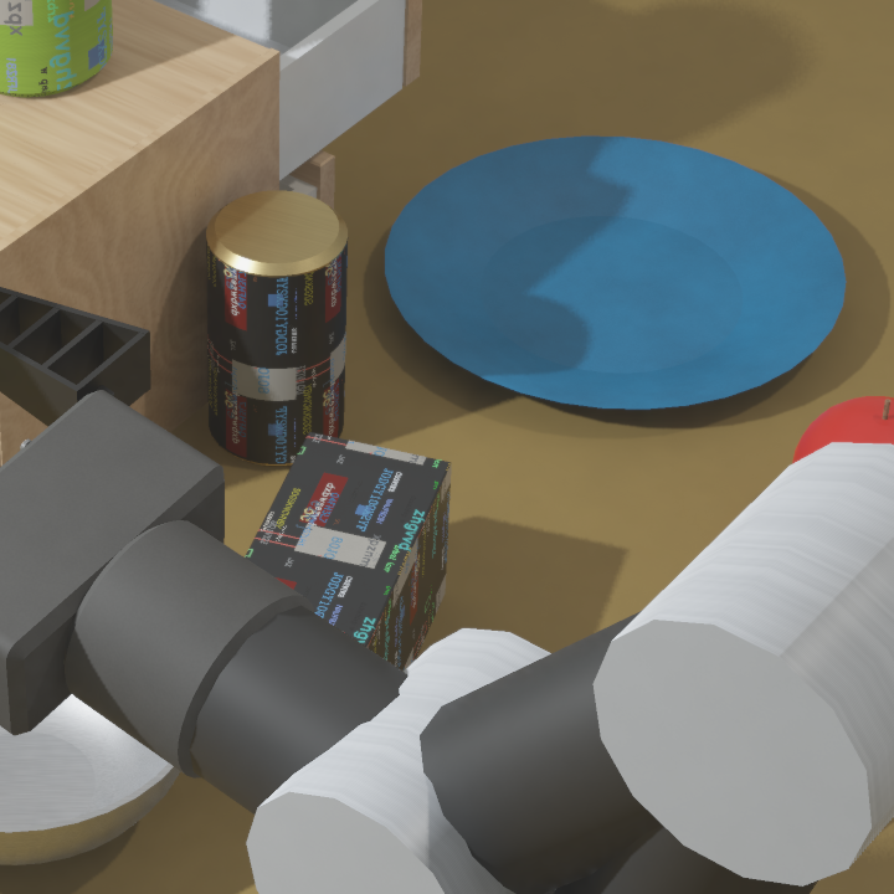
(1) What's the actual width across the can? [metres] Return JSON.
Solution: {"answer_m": 0.06}
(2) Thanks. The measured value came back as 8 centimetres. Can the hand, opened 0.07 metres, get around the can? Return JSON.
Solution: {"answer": false}
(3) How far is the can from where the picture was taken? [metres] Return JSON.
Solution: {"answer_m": 1.87}
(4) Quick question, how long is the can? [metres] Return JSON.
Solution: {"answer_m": 0.16}
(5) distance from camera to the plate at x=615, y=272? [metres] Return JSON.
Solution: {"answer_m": 2.07}
